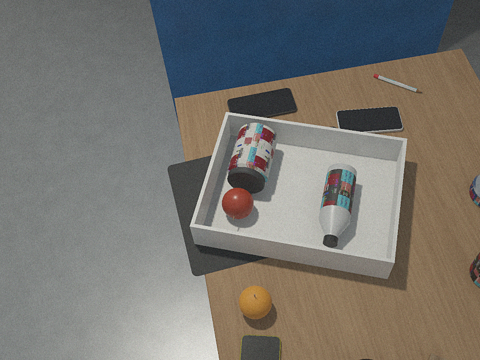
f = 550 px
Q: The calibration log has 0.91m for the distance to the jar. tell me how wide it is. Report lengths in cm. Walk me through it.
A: Depth = 91.0 cm (from the question)
Edges: (233, 151), (271, 162)
Size in pixels = √((271 − 233)² + (162 − 151)²) = 40 px
Physical size = depth × size in pixels ÷ focal length = 91.0 × 40 ÷ 550 = 6.6 cm
